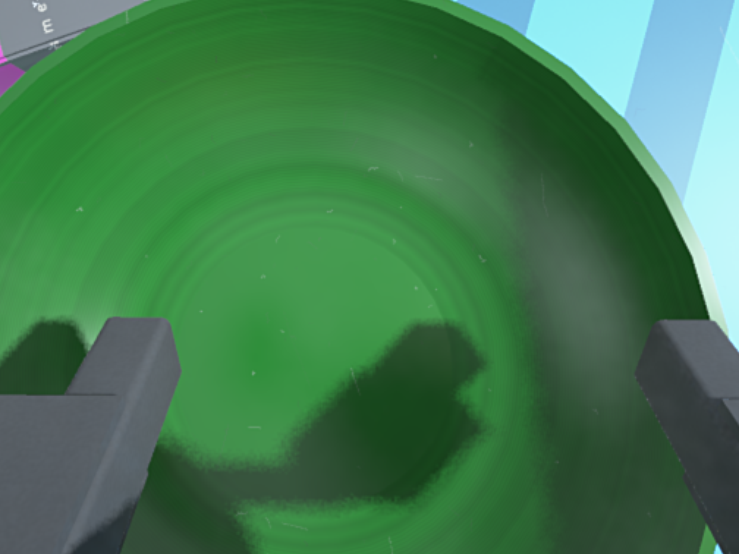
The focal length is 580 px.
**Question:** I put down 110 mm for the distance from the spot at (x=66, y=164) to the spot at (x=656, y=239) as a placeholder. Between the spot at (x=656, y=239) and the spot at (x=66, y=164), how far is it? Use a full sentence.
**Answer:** As the crow flies, the spot at (x=66, y=164) to the spot at (x=656, y=239) is 142 mm.

